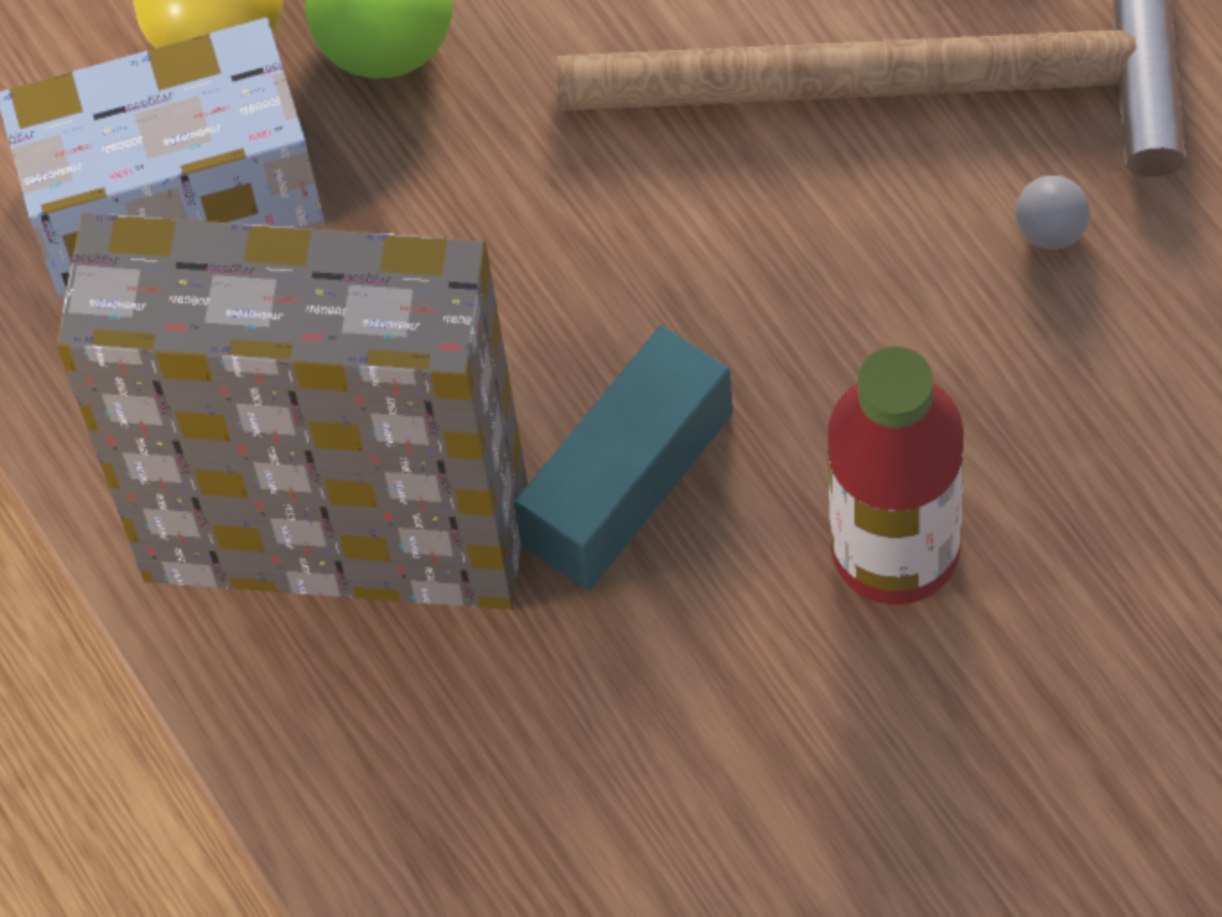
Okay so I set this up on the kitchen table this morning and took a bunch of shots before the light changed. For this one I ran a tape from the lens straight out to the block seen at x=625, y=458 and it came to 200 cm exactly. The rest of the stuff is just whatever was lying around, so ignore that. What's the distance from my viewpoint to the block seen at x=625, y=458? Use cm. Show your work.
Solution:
Distance from the camera = 200.0 cm (given)
So the depth is 200.0 cm.
